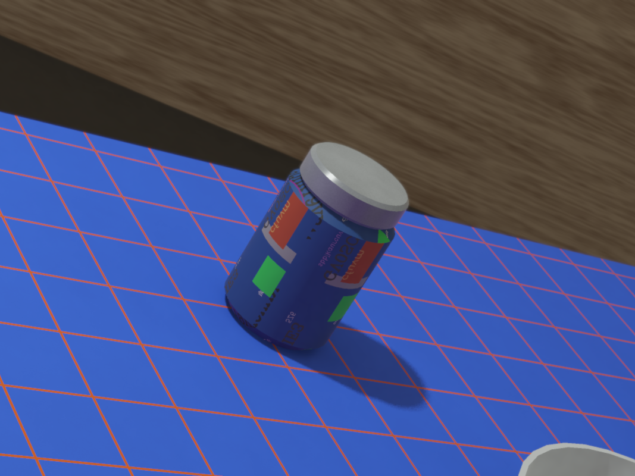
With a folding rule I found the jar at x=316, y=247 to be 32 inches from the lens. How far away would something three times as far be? 96 inches.
